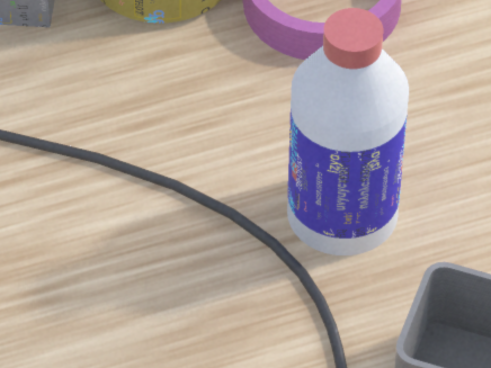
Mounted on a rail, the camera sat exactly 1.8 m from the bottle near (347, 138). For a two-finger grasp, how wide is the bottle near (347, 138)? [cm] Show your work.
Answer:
Distance from the camera ~ 180.0 cm (from the question)
Opposite edges: (289, 129), (404, 133)
Size in pixels = sqrt((404 - 289)**2 + (133 - 129)**2) = 115 px
Focal length ~ 2520 px
Real size = distance from the camera * size in pixels / focal length = 180.0 * 115 / 2520 = 8.2 cm
